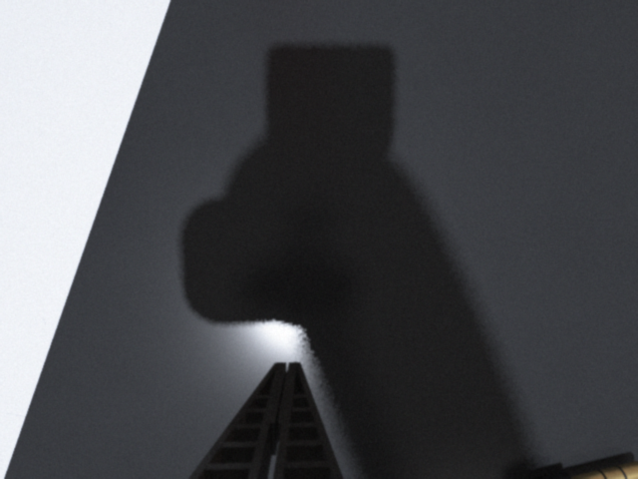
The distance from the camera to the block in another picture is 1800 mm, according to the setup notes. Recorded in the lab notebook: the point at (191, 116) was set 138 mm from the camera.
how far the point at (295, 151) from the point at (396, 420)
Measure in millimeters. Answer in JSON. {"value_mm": 103}
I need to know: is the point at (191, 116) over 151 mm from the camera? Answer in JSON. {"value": false}
